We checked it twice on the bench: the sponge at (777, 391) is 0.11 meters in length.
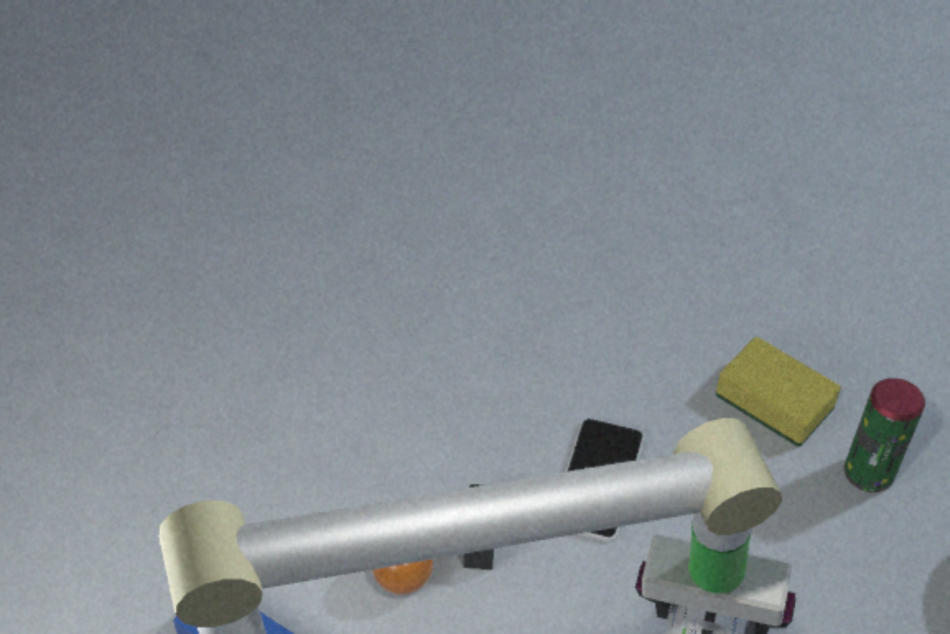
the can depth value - 1.39 meters
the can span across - 0.05 meters
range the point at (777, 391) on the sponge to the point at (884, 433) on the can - 0.14 meters
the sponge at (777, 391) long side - 0.11 meters
